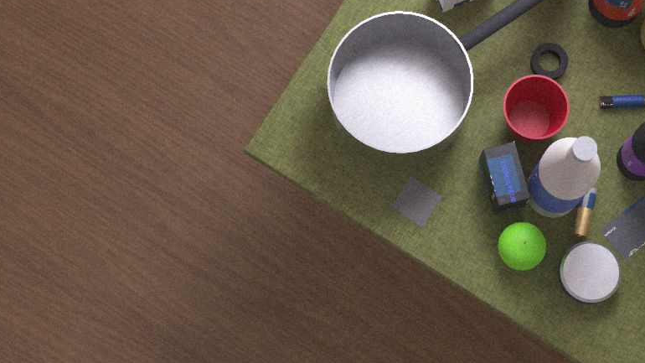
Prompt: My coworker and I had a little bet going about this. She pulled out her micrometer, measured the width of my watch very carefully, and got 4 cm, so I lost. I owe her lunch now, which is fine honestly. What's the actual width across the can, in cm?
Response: Approximately 8 cm.

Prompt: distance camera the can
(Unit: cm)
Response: Approximately 186 cm.

